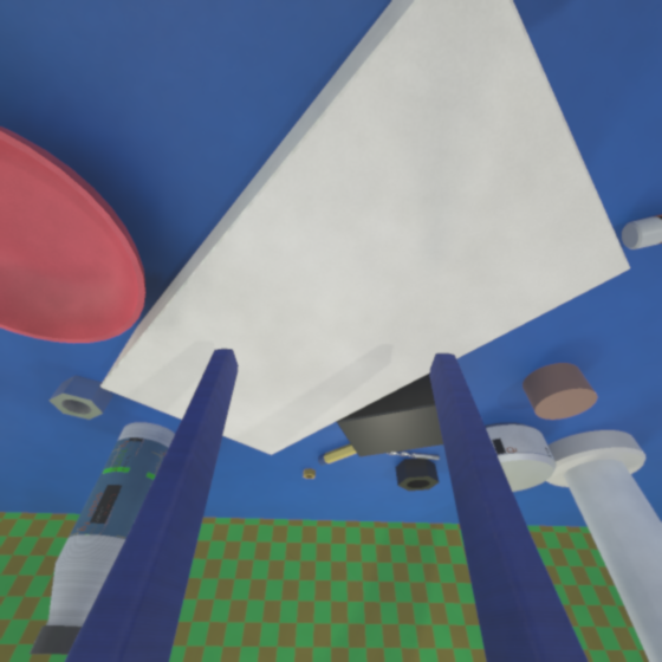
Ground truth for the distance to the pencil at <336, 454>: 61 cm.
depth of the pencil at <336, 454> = 61 cm
